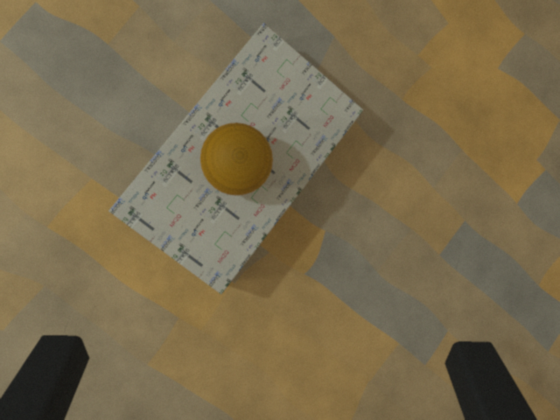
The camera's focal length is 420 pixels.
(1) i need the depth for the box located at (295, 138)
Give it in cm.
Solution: 37
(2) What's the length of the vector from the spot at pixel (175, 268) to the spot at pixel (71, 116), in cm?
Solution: 16.9
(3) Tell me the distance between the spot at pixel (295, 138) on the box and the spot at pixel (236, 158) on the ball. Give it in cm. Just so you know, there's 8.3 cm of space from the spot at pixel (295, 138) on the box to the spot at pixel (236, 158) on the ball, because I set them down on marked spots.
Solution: 8.3
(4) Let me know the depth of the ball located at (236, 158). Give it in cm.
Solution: 30.4
